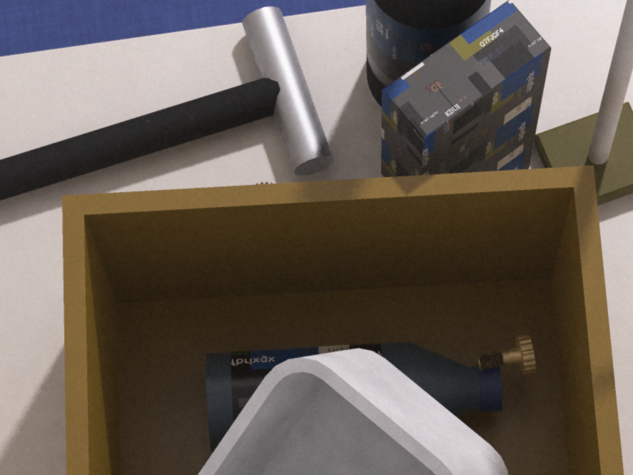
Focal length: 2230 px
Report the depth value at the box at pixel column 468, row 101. about 1.25 meters
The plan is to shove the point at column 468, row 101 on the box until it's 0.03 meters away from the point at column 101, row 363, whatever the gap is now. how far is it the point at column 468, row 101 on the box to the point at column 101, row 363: about 0.26 meters
